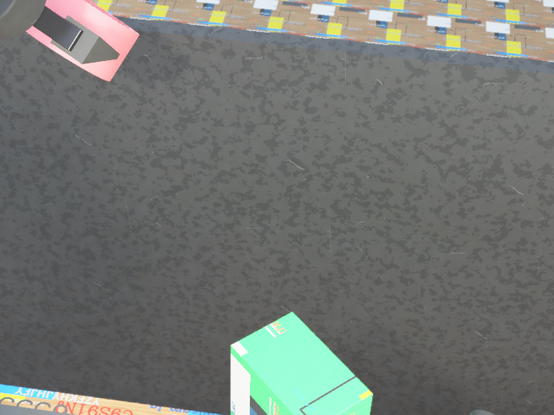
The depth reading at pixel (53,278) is 1304 millimetres.
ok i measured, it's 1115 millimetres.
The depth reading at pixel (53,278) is 1115 millimetres.
